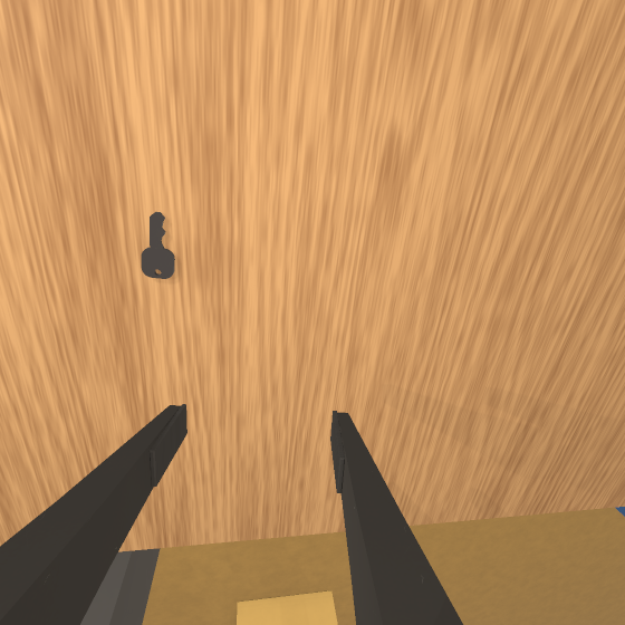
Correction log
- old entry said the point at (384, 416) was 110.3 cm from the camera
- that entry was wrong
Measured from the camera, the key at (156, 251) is 21 cm away.
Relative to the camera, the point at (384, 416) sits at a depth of 29.8 cm.
